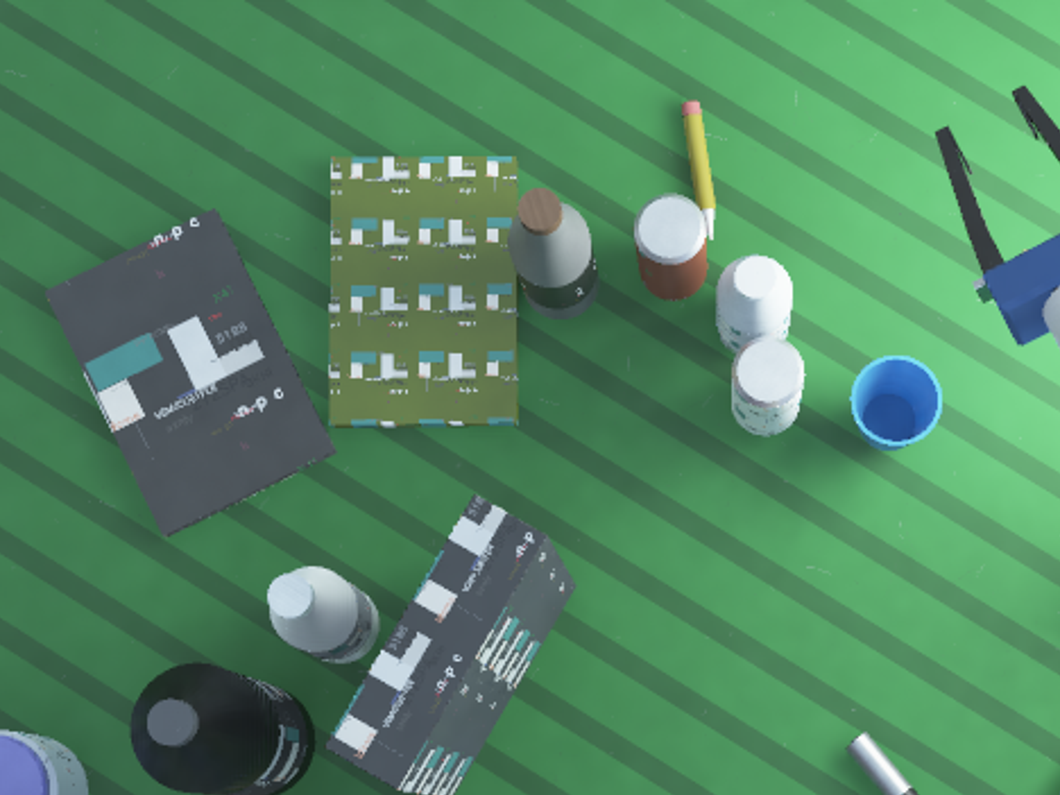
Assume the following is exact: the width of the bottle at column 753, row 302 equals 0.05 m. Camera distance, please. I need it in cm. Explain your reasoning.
Physical size = 5.0 cm (your figure)
Edges: (716, 304), (791, 304)
Size in the image = 791 - 716 = 75 px
Focal length ~ 2540 px
Depth = focal length * physical size / size in the image = 2540 * 5.0 / 75 = 169.3 cm
